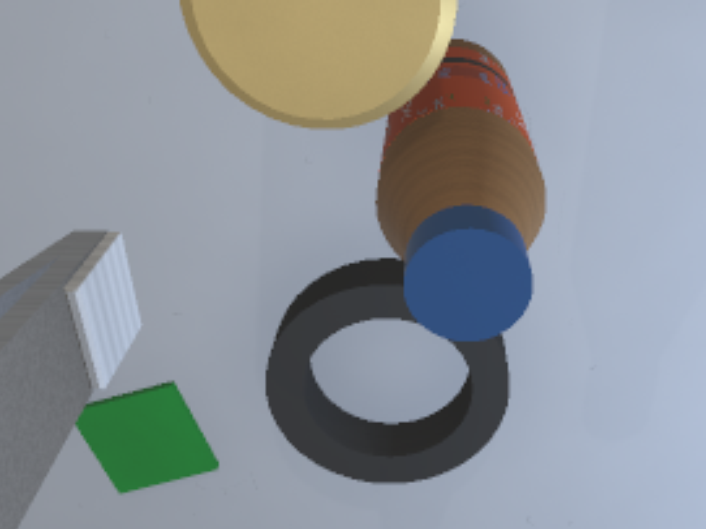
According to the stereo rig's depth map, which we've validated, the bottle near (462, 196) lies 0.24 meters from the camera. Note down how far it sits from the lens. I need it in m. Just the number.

0.24

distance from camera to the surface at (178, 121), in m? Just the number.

0.416

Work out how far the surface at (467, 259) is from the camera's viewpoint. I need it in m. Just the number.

0.222

